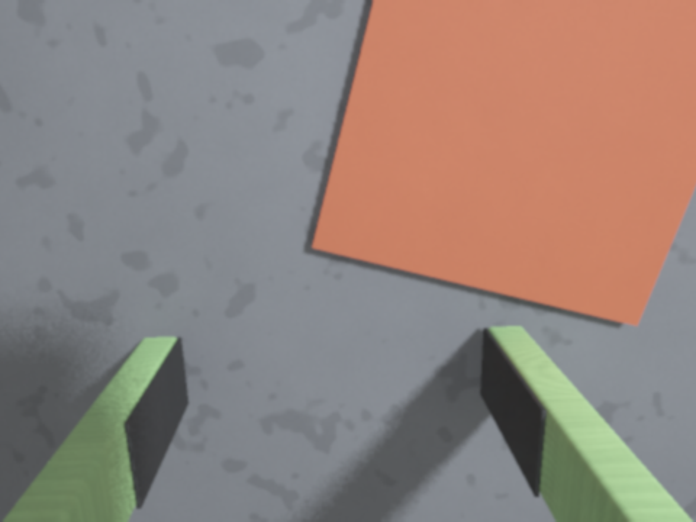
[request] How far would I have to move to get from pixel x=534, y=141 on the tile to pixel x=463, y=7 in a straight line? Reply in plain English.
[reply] The segment joining pixel x=534, y=141 on the tile and pixel x=463, y=7 has a length of 30 millimetres.
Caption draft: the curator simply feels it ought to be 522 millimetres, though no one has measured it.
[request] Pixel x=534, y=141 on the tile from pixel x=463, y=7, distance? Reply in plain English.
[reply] The 3D distance between pixel x=534, y=141 on the tile and pixel x=463, y=7 comes to 30 millimetres.
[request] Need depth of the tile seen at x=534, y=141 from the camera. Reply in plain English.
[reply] The distance between the lens and the tile seen at x=534, y=141 is 116 millimetres.
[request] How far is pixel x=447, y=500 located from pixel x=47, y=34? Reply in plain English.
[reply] The segment joining pixel x=447, y=500 and pixel x=47, y=34 has a length of 142 millimetres.
